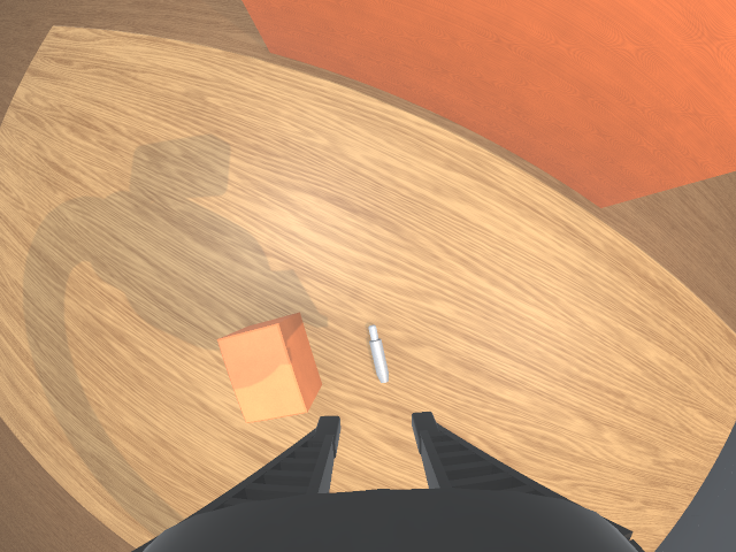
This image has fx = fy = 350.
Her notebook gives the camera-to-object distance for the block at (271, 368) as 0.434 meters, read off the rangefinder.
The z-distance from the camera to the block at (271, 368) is 0.434 meters.
